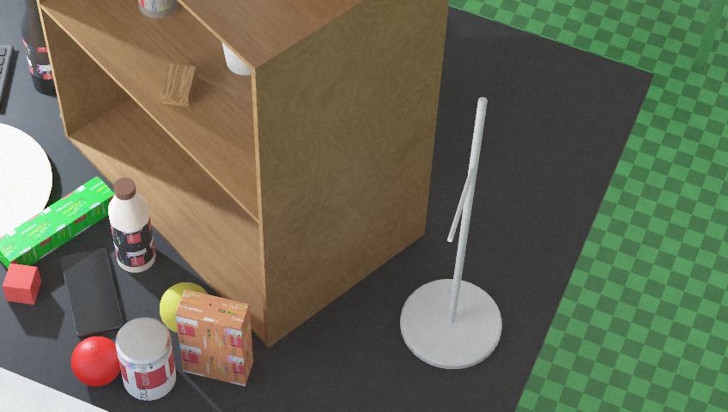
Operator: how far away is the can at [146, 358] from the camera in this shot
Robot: ~2.04 m
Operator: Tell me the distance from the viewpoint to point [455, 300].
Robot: ~2.15 m
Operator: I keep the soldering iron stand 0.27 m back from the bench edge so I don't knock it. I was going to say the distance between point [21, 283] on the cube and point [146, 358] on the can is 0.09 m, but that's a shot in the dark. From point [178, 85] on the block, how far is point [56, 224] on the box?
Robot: ~0.36 m
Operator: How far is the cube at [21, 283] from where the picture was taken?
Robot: ~2.19 m
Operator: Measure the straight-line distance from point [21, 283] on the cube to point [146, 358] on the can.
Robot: ~0.26 m
